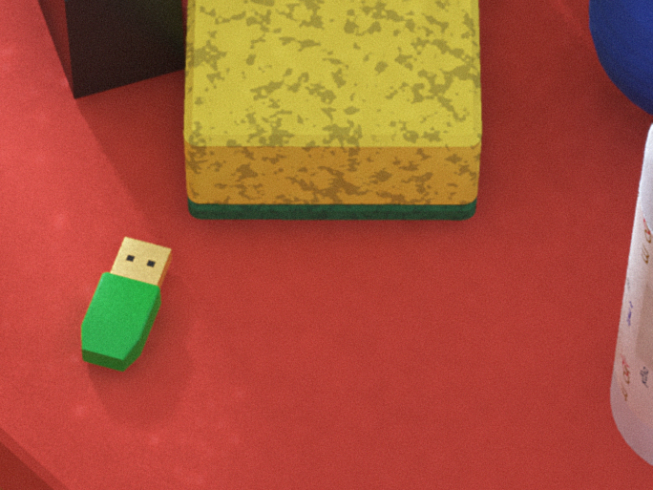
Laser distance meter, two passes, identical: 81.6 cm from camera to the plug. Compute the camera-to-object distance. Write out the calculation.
Depth = 81.6 cm (as stated)
So the depth is 81.6 cm.
